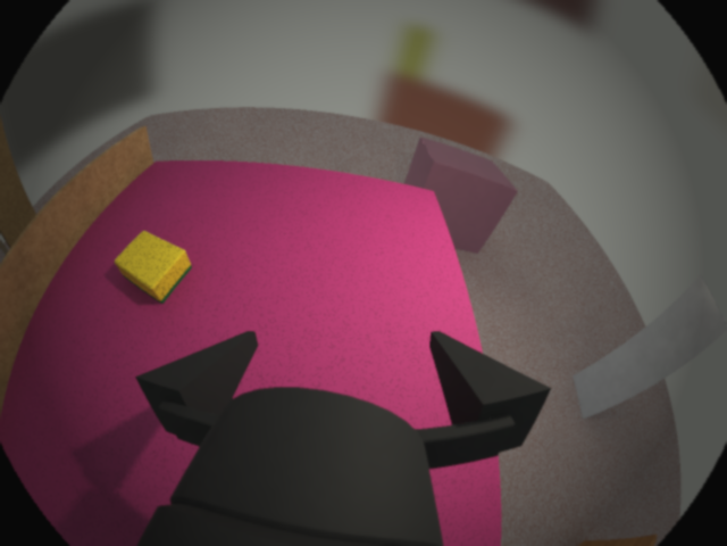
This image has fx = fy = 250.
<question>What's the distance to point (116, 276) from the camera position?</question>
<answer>238 millimeters.</answer>
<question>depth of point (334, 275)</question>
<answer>325 millimeters.</answer>
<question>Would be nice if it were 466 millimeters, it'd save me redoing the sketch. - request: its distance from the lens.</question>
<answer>325 millimeters.</answer>
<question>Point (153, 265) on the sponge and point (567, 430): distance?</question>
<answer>1967 millimeters.</answer>
